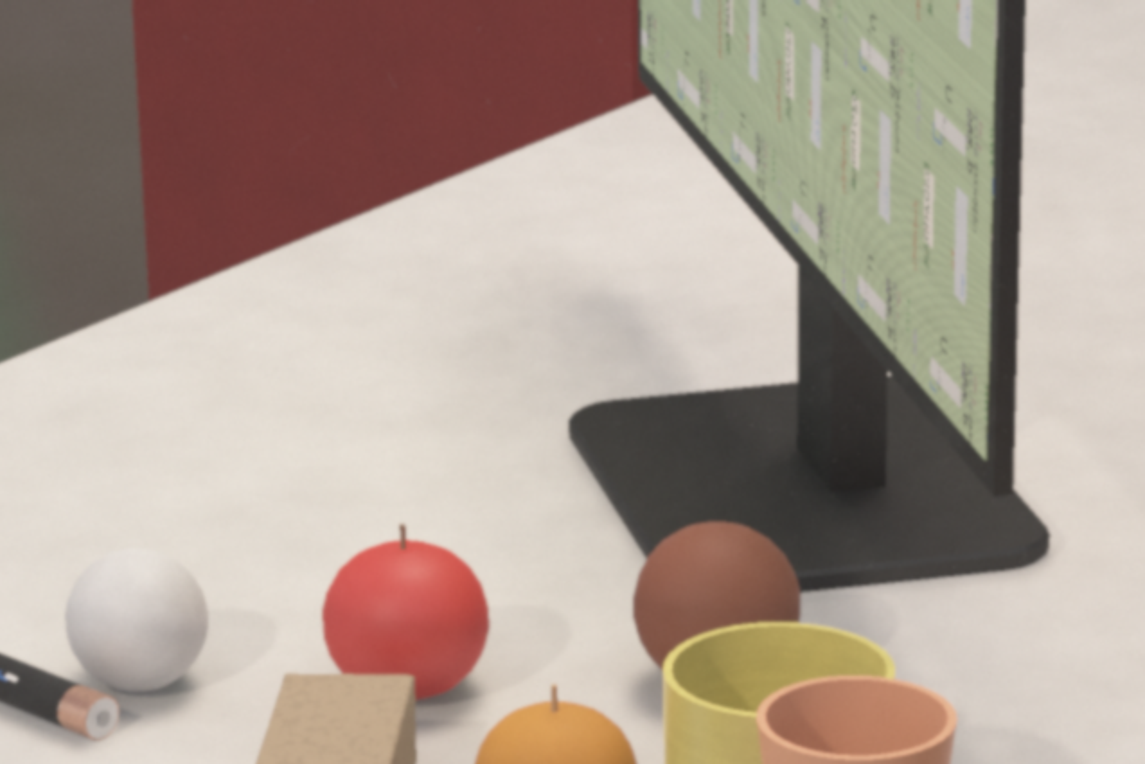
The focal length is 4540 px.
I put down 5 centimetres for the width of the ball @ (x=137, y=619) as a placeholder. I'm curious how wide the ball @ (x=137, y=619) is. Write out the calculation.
Depth ≈ 178.1 cm
Endpoints: (65, 620), (207, 620)
Size in the image = 207 − 65 = 142 px
Actual size = depth × size in the image / focal length = 178.1 × 142 / 4540 = 5.6 cm
